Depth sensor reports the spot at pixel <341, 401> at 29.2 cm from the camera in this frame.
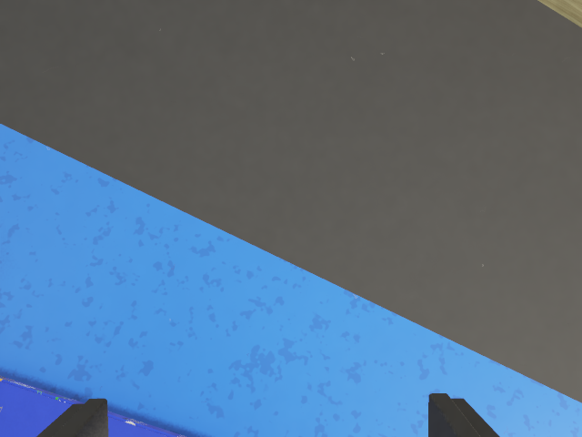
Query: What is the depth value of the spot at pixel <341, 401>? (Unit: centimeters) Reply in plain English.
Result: Using the given value, 29.2cm.
